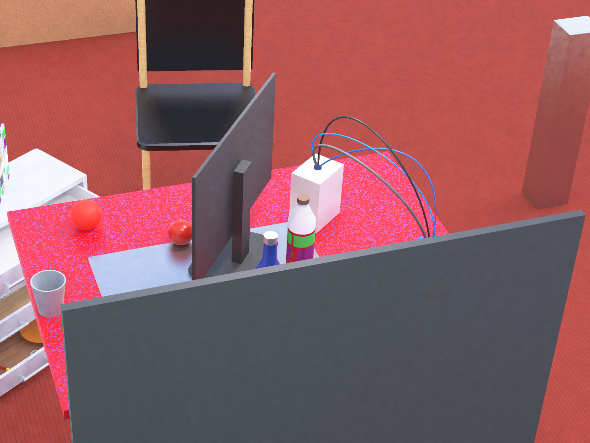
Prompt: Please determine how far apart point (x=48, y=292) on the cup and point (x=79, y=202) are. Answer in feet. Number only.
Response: 1.2

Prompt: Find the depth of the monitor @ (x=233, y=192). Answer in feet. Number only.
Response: 9.7

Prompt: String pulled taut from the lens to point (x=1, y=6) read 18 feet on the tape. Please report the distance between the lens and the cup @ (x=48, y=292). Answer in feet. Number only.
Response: 9.2

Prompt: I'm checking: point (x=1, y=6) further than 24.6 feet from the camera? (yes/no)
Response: no

